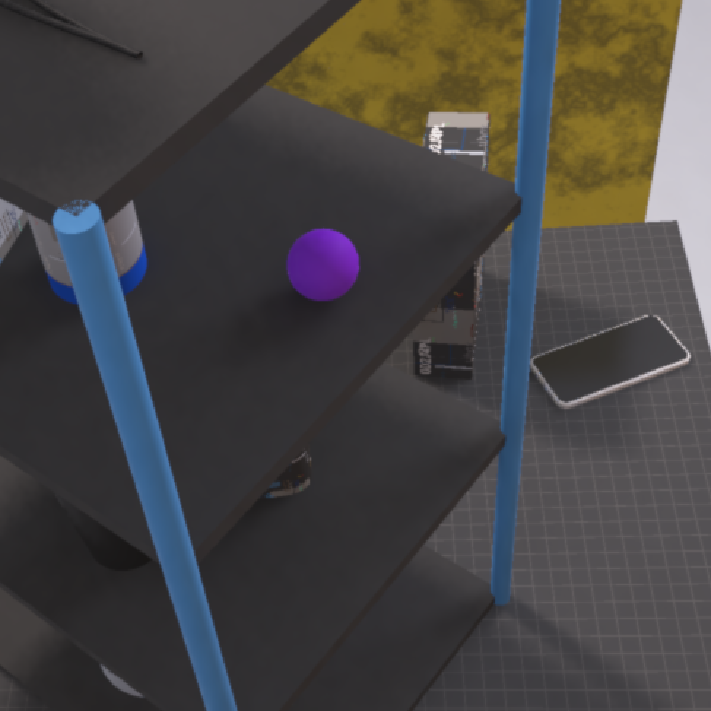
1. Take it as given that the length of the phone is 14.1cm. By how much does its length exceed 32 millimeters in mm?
109 millimeters
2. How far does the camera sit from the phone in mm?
1236 millimeters
